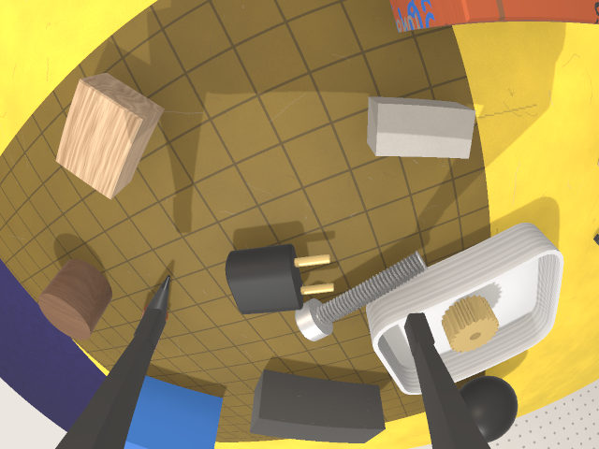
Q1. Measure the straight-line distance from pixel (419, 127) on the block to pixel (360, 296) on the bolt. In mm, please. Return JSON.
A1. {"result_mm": 89}

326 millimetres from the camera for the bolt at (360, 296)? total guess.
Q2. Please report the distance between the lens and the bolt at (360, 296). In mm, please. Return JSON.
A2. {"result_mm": 153}

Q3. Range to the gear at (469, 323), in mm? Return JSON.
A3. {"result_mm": 157}

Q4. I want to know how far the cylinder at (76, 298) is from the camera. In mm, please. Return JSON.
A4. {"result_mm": 145}

